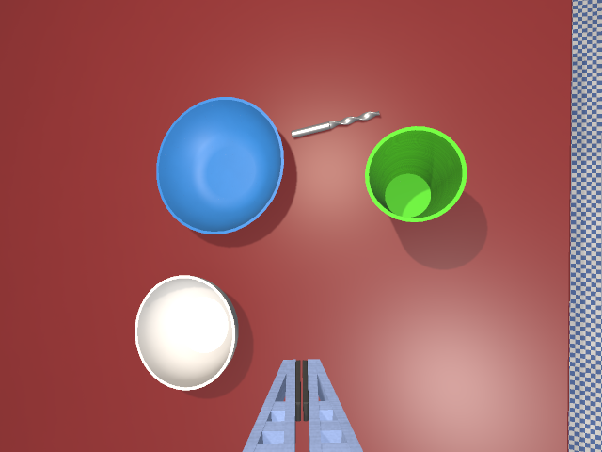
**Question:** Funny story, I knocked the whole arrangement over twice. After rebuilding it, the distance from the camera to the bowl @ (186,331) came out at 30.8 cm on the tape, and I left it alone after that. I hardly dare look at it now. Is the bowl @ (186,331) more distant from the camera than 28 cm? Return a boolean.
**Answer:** true

